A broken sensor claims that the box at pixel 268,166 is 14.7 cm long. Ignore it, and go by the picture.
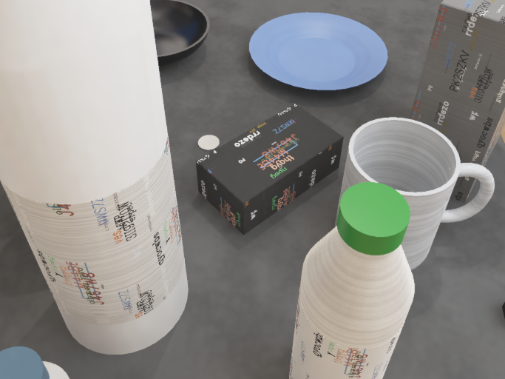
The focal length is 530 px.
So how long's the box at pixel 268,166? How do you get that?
Distance ≈ 45.8 cm
Edges: (211, 204), (324, 124)
Apparent size = sqrt((324 - 211)^2 + (204 - 124)^2) = 138 px
Real size = distance * apparent size / focal length = 45.8 * 138 / 530 = 11.9 cm
